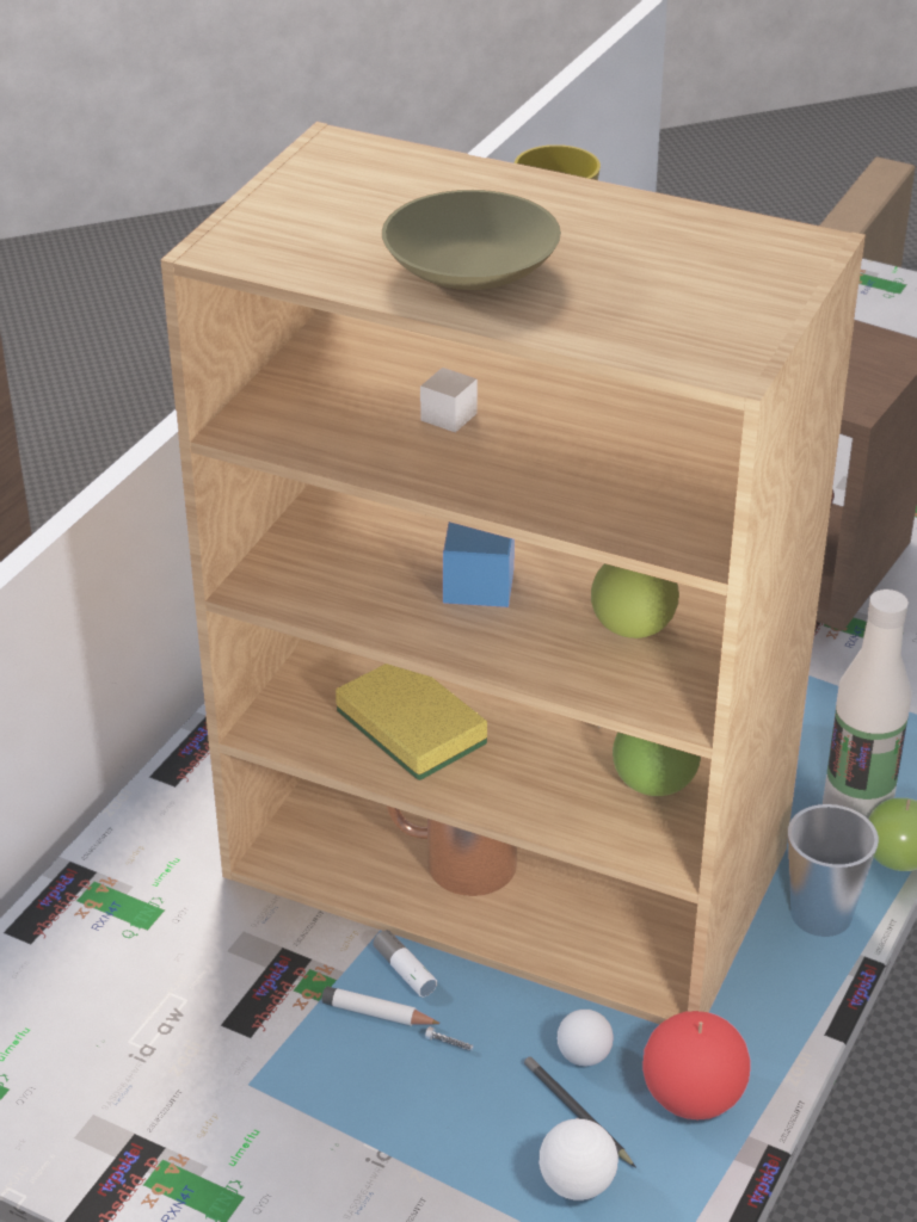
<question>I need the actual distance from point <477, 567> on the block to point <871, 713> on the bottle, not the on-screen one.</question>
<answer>Around 0.39 m.</answer>
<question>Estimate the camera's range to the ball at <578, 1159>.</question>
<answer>I'd estimate 1.54 m.</answer>
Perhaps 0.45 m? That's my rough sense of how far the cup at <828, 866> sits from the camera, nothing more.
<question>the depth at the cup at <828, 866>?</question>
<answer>That's 1.72 m.</answer>
